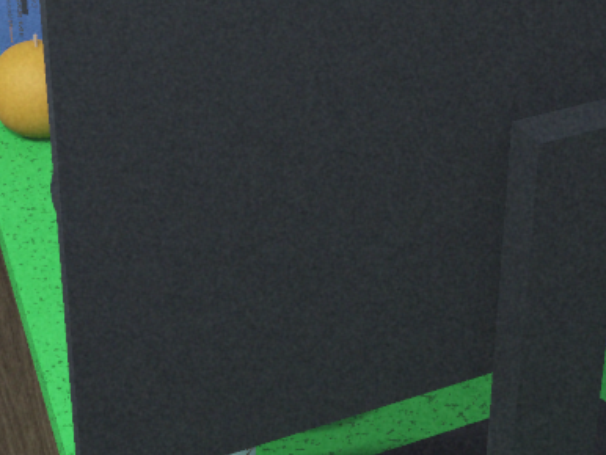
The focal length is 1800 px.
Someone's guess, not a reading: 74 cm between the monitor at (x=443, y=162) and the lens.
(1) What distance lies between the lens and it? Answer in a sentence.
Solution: I'd estimate 88.4 cm.
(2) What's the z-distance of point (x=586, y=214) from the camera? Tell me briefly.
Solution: Roughly 90.9 cm.
